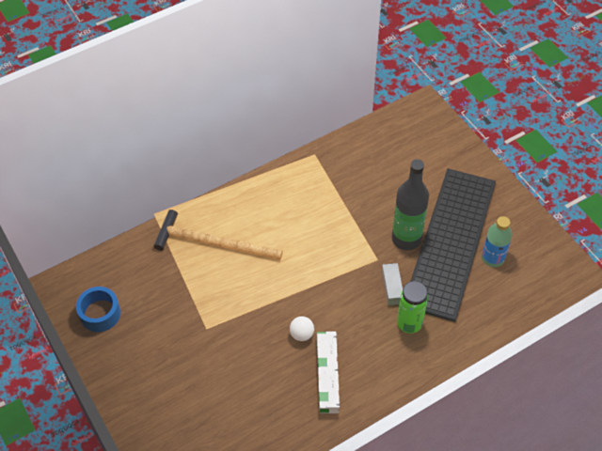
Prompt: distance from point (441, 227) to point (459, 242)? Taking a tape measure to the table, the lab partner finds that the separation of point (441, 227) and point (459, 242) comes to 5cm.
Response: 5cm

